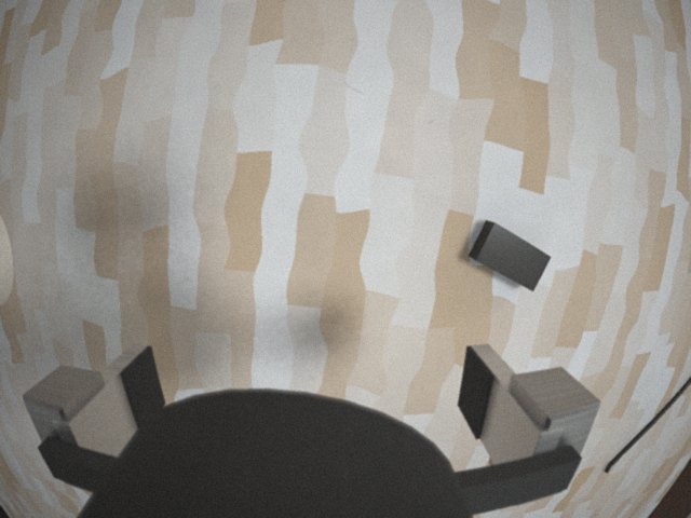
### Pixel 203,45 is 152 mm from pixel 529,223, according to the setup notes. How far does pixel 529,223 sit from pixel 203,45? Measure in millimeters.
In the real scene, pixel 203,45 and pixel 529,223 are separated by 152 mm, point to point.

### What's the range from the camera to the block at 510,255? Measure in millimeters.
The block at 510,255 is at a depth of 122 mm.

